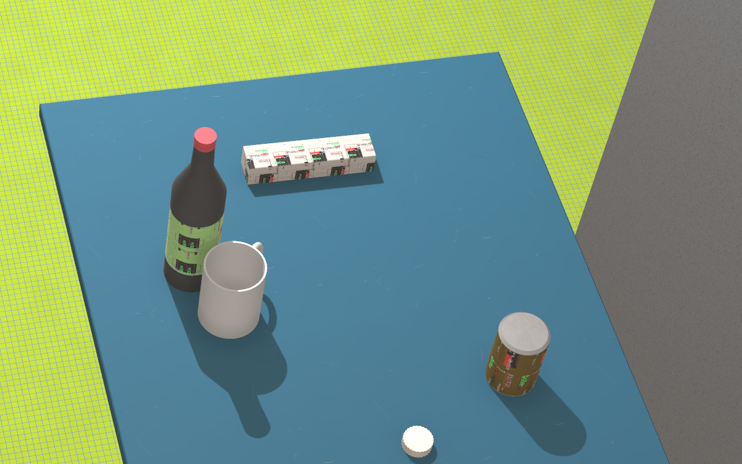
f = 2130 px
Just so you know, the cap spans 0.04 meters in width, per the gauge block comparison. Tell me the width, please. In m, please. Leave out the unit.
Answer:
0.04
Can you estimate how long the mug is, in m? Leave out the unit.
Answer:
0.13
